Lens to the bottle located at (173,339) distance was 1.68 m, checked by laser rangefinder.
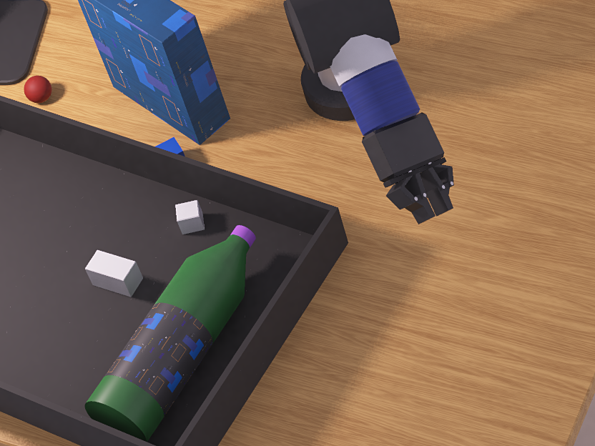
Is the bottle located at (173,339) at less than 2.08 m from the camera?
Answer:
yes
